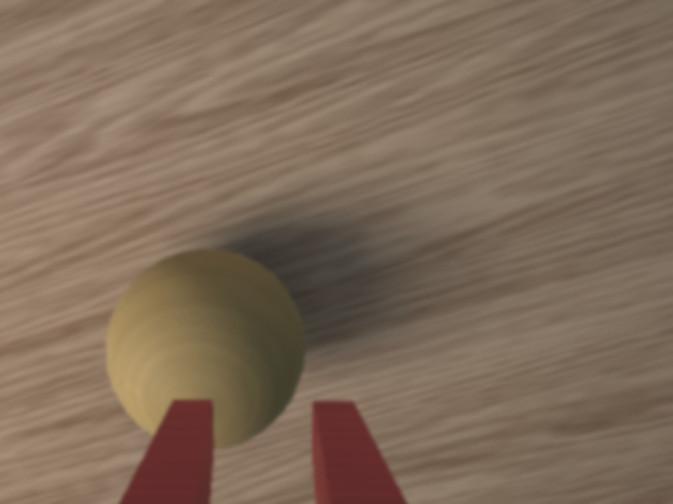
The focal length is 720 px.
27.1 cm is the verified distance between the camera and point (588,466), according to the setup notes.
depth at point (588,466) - 27.1 cm
